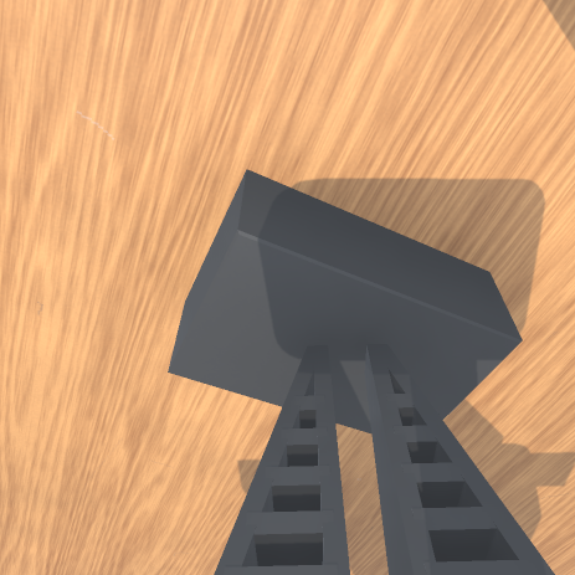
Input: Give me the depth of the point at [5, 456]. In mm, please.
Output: 198 mm
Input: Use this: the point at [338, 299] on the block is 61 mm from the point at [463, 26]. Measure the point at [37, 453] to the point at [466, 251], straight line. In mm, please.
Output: 163 mm
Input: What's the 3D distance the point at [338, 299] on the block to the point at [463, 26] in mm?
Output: 61 mm
